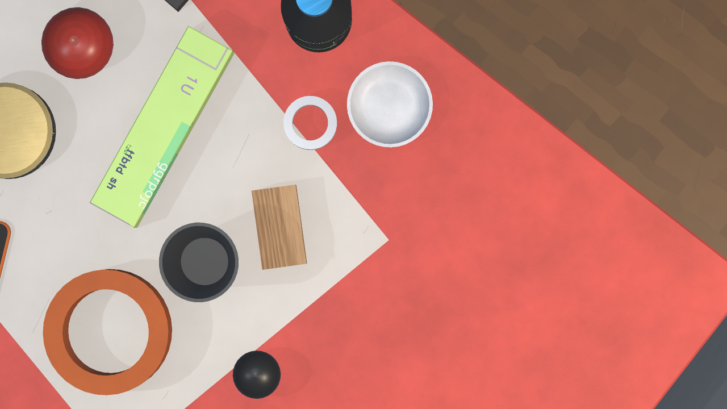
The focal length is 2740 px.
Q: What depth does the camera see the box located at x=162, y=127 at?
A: 2.43 metres
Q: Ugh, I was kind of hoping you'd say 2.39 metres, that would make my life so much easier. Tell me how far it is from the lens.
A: 2.43 metres
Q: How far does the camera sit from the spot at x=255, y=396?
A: 2.43 metres
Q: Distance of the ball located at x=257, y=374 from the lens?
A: 2.42 metres
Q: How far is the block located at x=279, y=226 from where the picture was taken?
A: 2.44 metres
